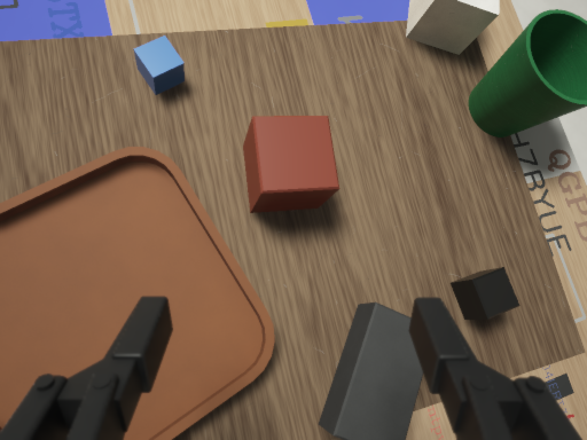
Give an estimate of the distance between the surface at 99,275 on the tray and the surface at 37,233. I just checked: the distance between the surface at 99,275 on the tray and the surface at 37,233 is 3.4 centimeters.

3.4 centimeters

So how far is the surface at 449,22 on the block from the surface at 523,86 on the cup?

Straight line: 6.4 centimeters.

